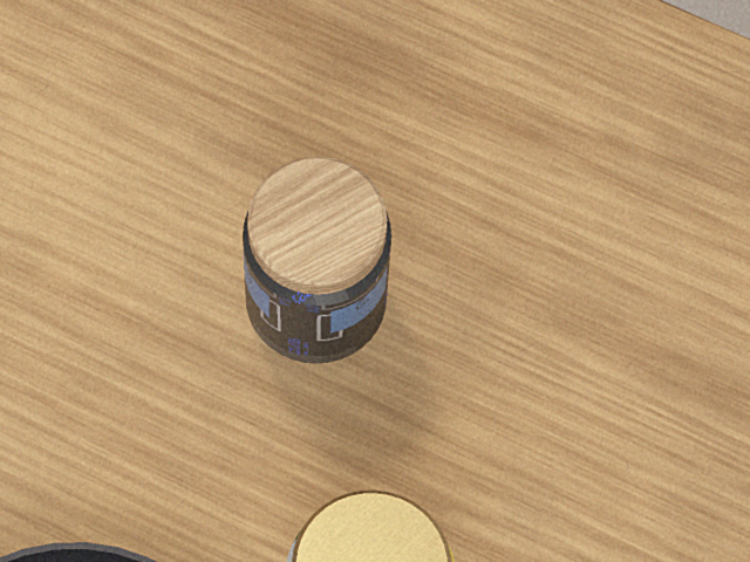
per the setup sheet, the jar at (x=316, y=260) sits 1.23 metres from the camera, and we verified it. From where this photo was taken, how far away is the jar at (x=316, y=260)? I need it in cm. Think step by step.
Depth = 123.0 cm (as stated)
Answer: 123.0 cm
